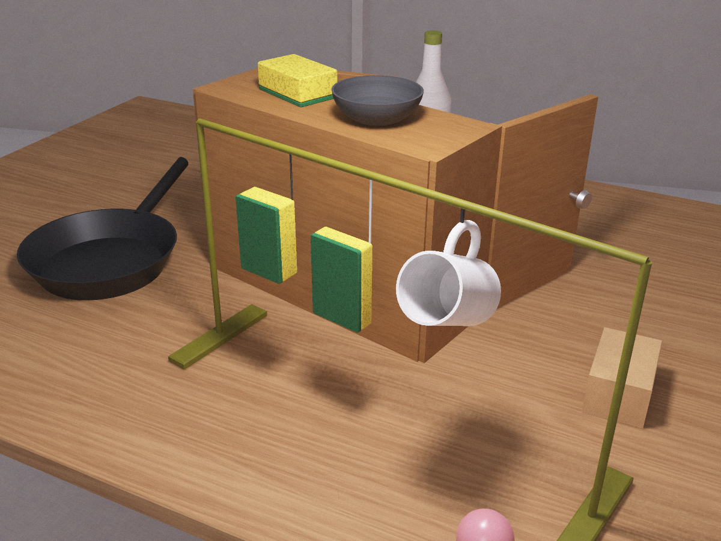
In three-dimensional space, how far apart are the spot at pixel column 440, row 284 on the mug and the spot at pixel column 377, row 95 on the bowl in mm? 339
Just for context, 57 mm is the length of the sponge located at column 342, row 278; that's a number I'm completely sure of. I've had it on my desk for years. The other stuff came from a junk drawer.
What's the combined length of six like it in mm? 342
